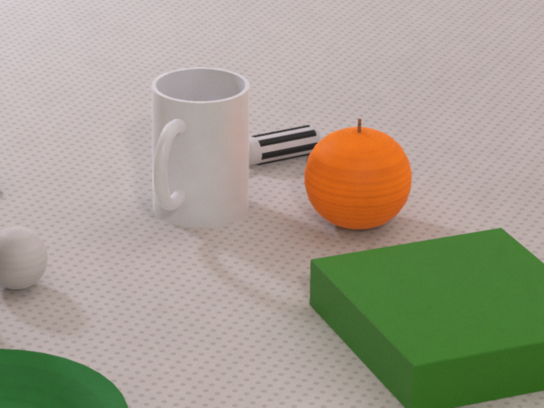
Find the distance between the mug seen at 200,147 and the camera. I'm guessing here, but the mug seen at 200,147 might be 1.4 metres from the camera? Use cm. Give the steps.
Actual size ≈ 12.0 cm
Edges: (200, 67), (200, 227)
Size in pixels = 227 − 67 = 160 px
Focal length ≈ 2140 px
Depth = focal length × actual size / size in pixels = 2140 × 12.0 / 160 = 160.5 cm
